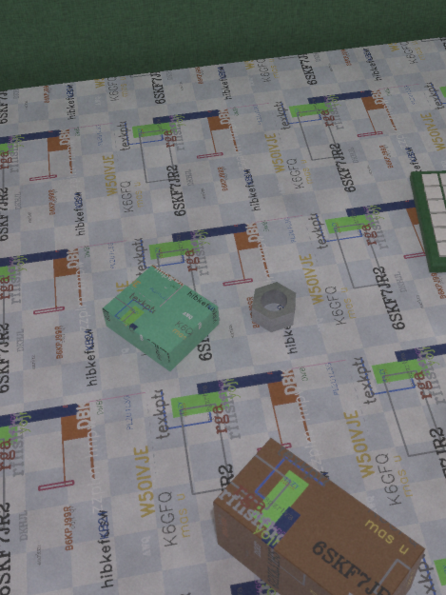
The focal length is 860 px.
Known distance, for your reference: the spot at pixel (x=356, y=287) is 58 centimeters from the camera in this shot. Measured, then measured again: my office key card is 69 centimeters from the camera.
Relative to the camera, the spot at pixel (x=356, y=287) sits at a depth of 58 centimeters.
